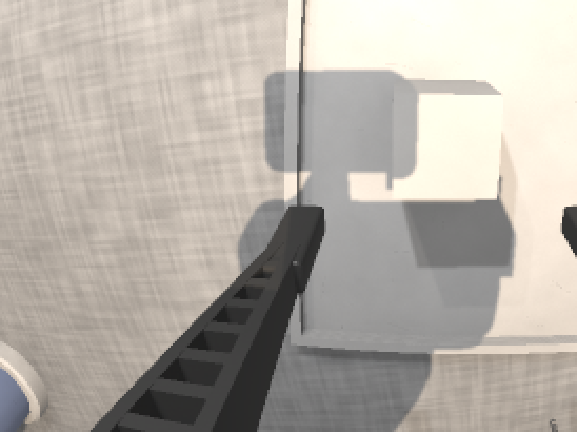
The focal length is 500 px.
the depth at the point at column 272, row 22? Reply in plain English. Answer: Roughly 10.5 inches.
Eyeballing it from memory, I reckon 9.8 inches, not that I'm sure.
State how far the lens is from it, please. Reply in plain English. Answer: Roughly 10.5 inches.
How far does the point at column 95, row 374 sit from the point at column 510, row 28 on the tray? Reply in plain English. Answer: The distance is about 16.3 inches.
